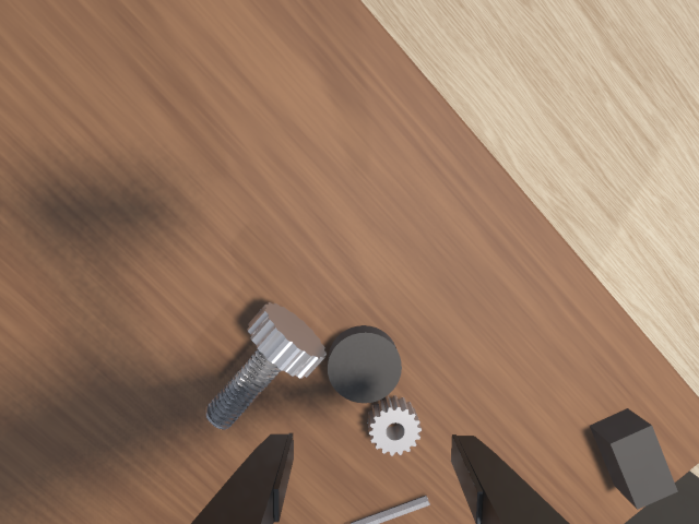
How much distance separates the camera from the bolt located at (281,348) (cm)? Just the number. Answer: 21.3
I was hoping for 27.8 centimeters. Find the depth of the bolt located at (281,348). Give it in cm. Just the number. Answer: 21.3
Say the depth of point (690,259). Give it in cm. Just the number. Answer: 92.2
